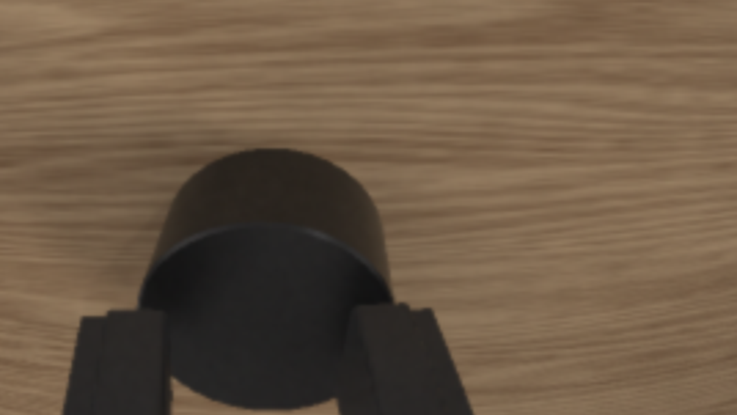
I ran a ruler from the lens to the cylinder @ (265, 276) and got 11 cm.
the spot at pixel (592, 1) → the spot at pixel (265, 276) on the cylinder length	8.3 cm
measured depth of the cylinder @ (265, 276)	11 cm
